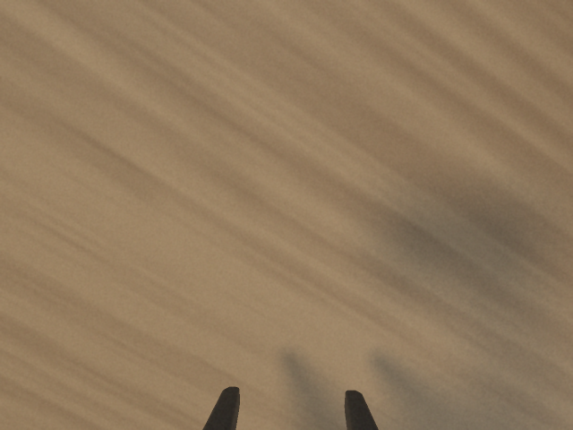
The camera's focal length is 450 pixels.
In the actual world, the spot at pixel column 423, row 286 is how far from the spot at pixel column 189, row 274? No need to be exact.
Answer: Just about 7 cm.
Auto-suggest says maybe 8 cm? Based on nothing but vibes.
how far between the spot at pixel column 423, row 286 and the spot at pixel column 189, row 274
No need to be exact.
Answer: Roughly 7 cm in a straight line.
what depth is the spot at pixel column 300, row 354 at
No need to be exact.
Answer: It's about 13 cm away.
